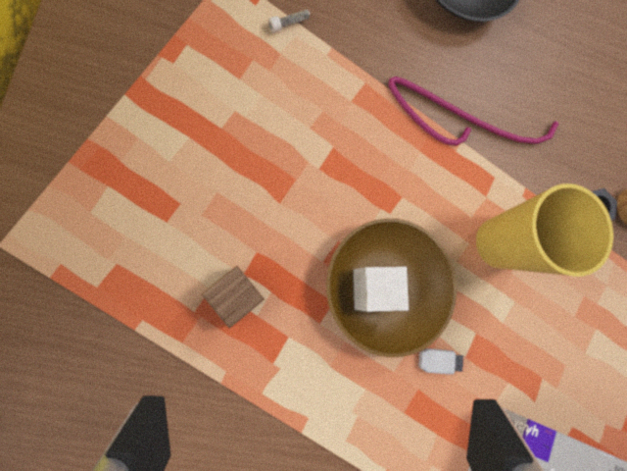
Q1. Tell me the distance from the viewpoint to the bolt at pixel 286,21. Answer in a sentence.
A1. I'd estimate 36.8 centimetres.

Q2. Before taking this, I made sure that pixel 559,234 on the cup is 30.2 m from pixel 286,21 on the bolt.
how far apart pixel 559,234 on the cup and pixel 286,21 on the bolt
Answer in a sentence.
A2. 30.2 m can't be right. It looks like about 30.2 centimetres.

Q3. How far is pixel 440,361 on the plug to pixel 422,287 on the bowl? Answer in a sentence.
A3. The distance is about 6.4 centimetres.

